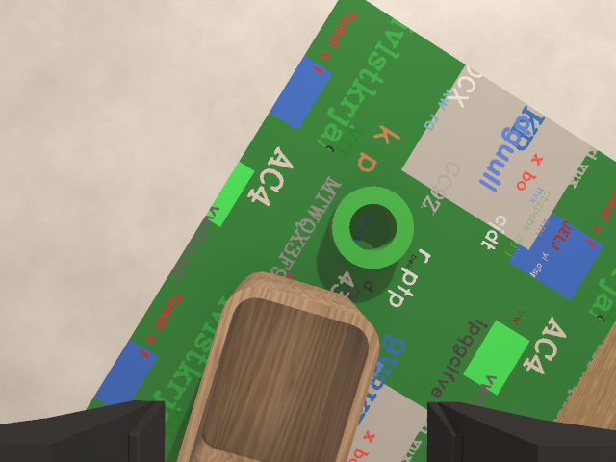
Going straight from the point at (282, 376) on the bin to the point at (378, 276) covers 0.098 m.
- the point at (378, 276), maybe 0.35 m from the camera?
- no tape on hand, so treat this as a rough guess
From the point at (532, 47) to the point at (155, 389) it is 0.362 m.
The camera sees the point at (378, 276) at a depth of 0.345 m.
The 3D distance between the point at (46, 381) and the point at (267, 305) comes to 0.161 m.
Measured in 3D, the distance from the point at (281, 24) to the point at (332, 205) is 0.132 m.
